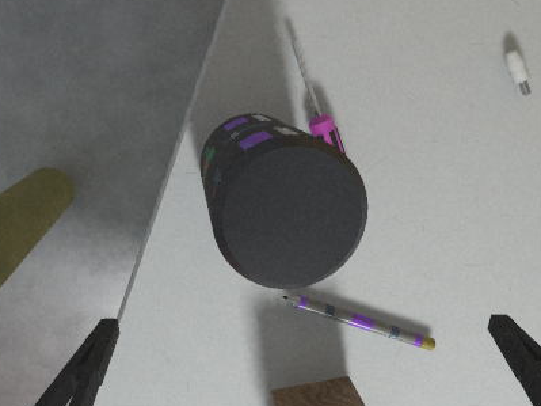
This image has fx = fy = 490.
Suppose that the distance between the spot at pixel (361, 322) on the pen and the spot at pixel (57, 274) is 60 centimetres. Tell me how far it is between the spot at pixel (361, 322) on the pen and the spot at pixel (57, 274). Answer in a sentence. The Euclidean distance from the spot at pixel (361, 322) on the pen to the spot at pixel (57, 274) measures 60 centimetres.
